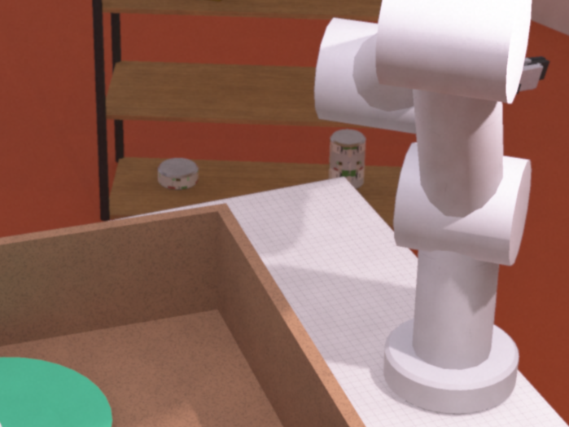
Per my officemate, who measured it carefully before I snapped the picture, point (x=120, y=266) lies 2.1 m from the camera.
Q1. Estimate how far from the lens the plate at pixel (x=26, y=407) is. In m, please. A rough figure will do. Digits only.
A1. 2

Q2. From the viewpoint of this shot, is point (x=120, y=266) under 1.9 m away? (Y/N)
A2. N

